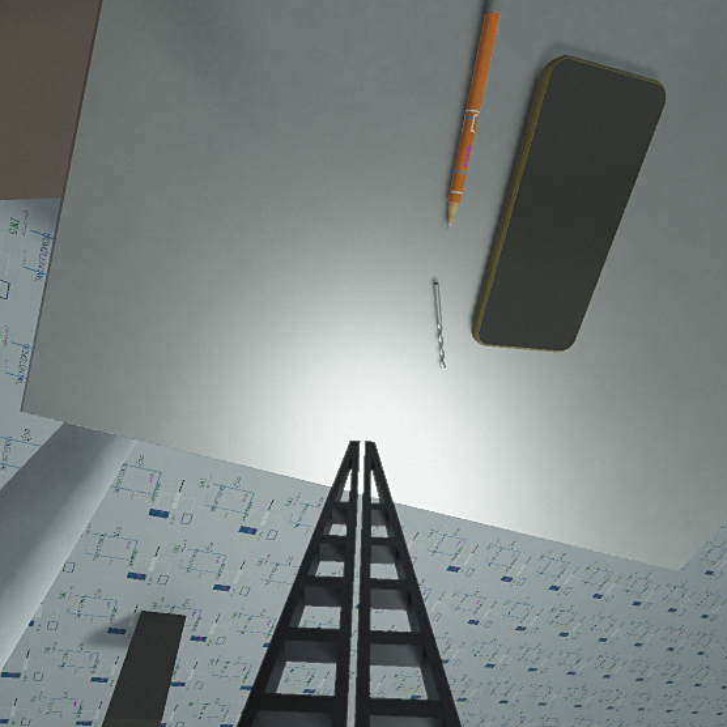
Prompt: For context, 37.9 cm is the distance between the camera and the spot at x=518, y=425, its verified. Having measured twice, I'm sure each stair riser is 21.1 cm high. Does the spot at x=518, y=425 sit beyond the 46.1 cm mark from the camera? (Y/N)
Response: N

